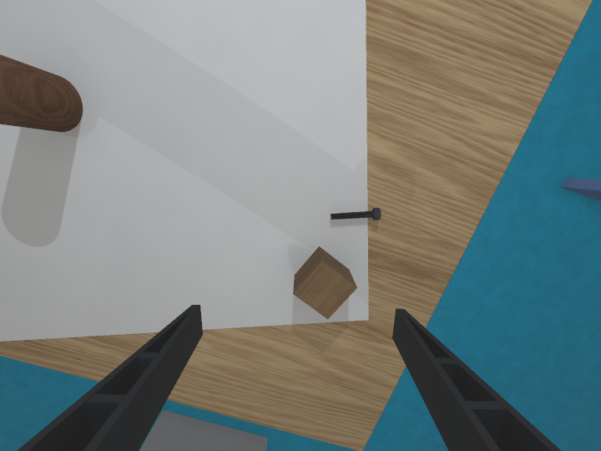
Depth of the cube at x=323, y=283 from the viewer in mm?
203 mm.
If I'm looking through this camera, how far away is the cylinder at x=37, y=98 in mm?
172 mm.
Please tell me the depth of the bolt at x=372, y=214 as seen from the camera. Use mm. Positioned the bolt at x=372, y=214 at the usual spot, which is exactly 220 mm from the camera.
220 mm.
